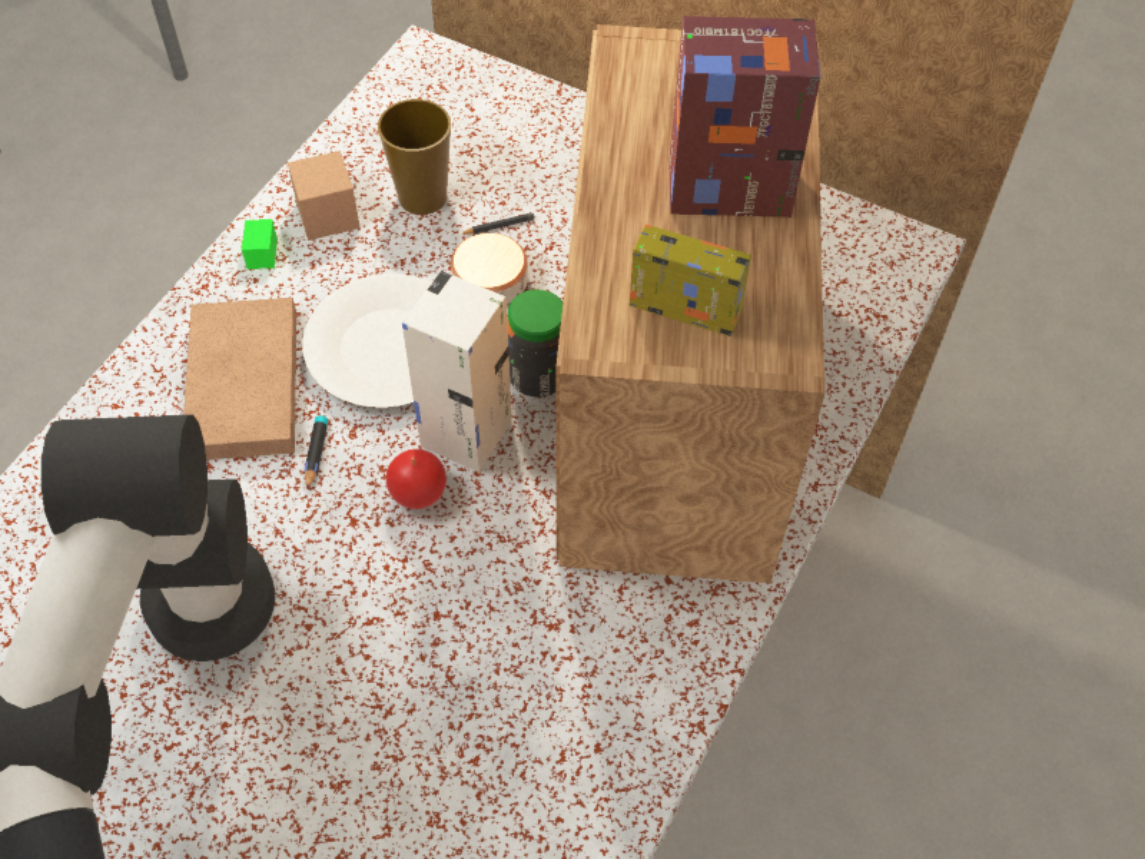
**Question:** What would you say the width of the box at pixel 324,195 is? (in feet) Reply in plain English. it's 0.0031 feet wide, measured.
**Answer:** Roughly 0.2 feet. The 0.0031 feet figure must have the wrong number or unit.

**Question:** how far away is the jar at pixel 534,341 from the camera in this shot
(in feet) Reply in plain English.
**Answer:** Approximately 4.5 feet.

